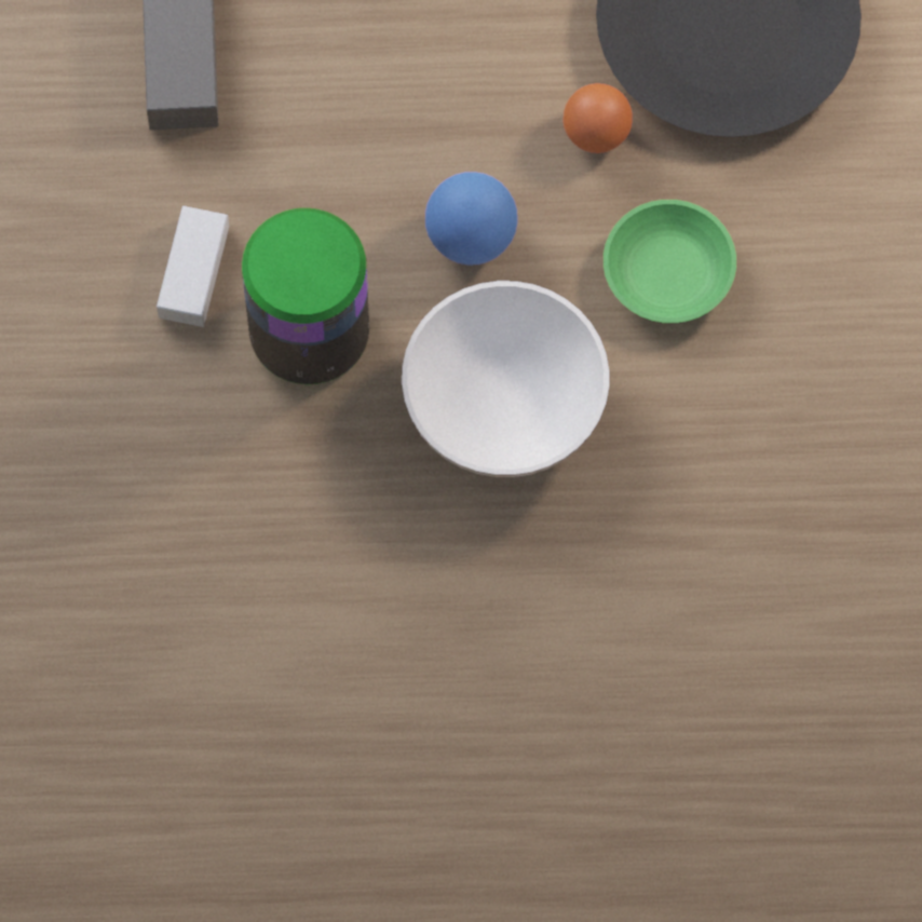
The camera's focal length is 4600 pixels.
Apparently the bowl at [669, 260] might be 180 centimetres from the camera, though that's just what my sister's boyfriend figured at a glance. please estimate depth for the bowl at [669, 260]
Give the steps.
Real span: about 8.1 cm
Opposite edges: (604, 261), (735, 261)
Apparent span = 735 - 604 = 131 px
Depth = focal length * real span / apparent span = 4600 * 8.1 / 131 = 284.4 cm
